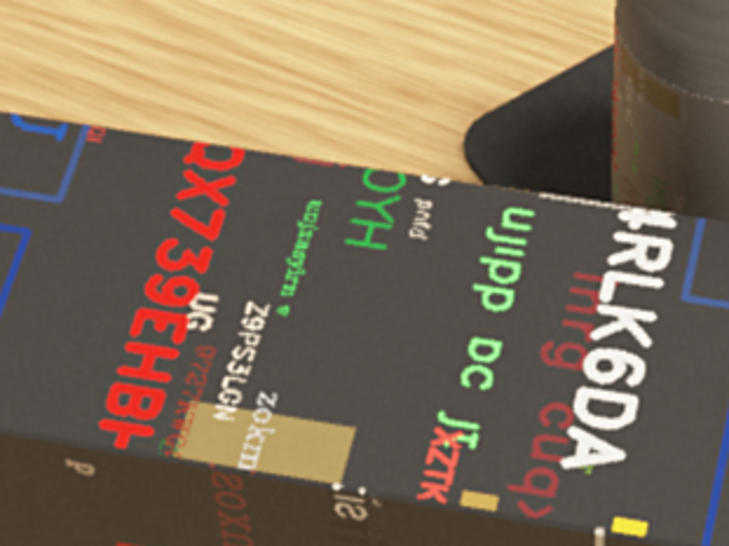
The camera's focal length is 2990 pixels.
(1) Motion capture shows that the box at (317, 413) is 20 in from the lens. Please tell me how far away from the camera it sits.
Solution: You said it's 20 in.
